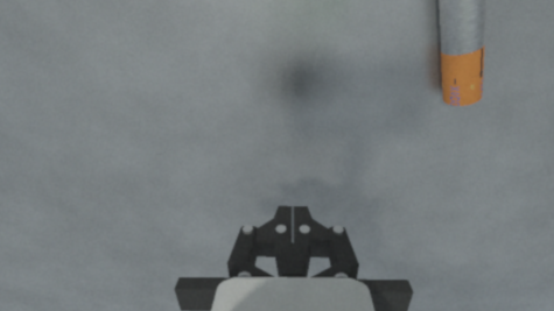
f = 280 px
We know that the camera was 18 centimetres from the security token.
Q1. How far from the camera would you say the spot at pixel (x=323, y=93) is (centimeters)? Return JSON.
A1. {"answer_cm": 18.6}

